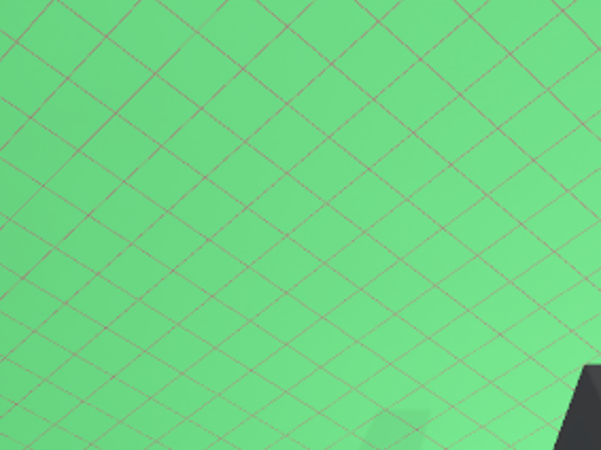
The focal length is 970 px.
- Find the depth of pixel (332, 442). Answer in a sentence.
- The depth of pixel (332, 442) is 8.1 inches.
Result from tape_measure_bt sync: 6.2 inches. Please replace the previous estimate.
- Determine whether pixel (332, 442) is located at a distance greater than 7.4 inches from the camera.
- no
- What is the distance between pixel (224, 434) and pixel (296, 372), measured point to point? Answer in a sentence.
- Measured in 3D, the distance from pixel (224, 434) to pixel (296, 372) is 0.7 inches.
